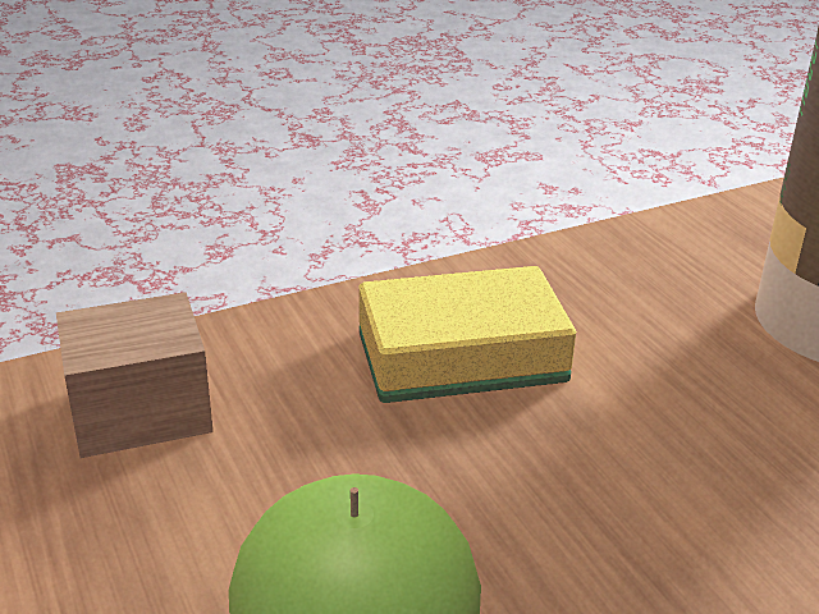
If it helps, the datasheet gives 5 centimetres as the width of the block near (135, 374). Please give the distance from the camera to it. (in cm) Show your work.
Physical size = 5.0 cm, as given
Edge pixels: (67, 385), (205, 359)
Size in the image = sqrt((205 - 67)^2 + (385 - 359)^2) = 140 px
Focal length: about 1110 px
Distance = focal length * physical size / size in the image = 1110 * 5.0 / 140 = 39.6 cm
